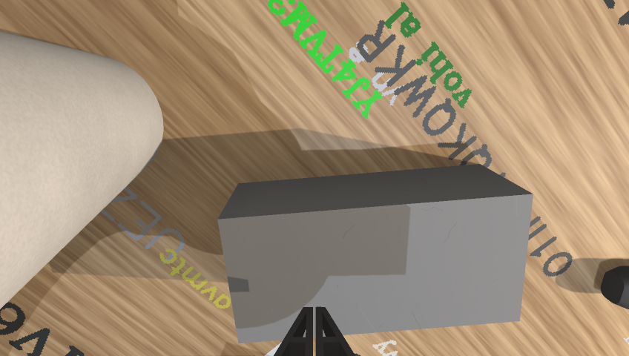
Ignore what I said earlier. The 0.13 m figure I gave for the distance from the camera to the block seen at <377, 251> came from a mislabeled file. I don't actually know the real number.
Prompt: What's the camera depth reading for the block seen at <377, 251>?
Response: 0.121 m

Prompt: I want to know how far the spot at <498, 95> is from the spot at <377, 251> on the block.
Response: 0.08 m

